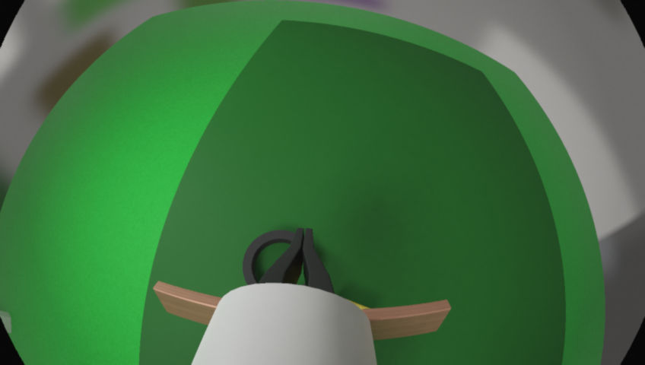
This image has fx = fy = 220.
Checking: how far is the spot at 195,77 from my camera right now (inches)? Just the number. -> 64
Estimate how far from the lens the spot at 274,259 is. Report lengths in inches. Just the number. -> 11.3
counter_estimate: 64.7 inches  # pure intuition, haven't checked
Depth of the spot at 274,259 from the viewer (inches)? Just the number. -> 11.3
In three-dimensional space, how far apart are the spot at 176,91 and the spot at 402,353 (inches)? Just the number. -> 86
